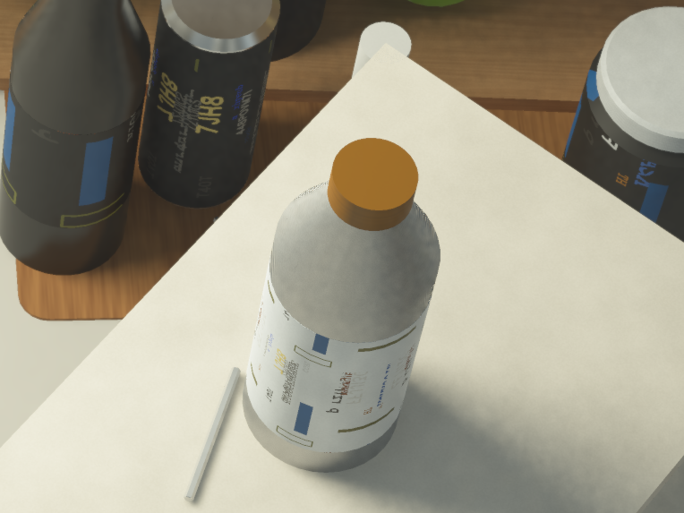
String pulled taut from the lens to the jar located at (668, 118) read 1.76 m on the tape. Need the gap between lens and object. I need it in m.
Based on your figure, 1.76 m.
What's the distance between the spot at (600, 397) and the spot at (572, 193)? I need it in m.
Straight line: 0.09 m.
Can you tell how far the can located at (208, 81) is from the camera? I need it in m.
1.77 m from the camera.
